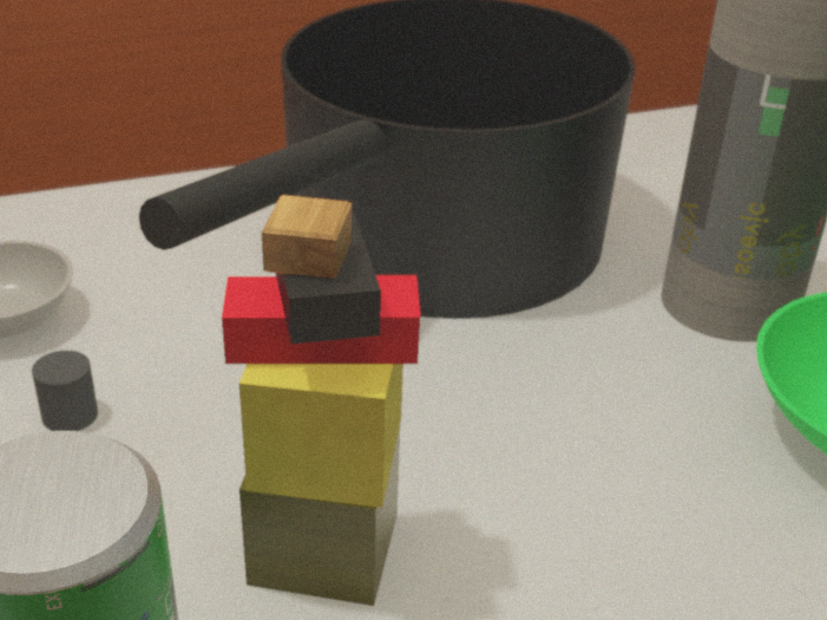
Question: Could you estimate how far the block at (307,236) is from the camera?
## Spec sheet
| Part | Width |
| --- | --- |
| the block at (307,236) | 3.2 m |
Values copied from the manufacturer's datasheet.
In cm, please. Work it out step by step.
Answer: 3.2 m can't be right, so I'll go by the picture.
Physical size: about 3.2 cm
Edge pixels: (261, 232), (350, 241)
Size in the image = sqrt((350 - 261)^2 + (241 - 232)^2) = 89 px
Focal length: about 1140 px
Depth = focal length * physical size / size in the image = 1140 * 3.2 / 89 = 41.0 cm
